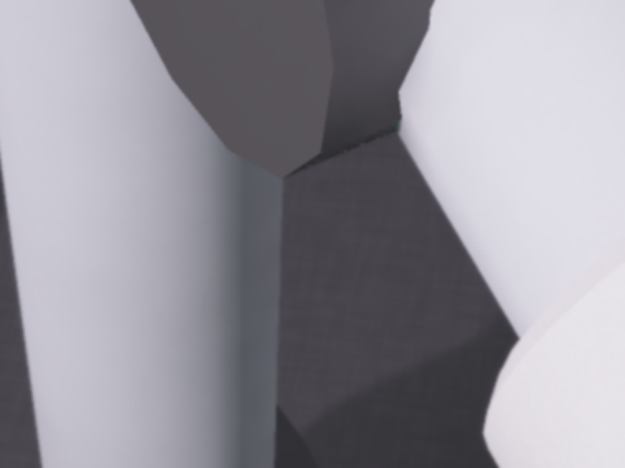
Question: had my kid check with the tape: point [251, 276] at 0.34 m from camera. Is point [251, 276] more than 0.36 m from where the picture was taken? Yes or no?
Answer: No

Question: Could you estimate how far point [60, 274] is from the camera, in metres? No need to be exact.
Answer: 0.33

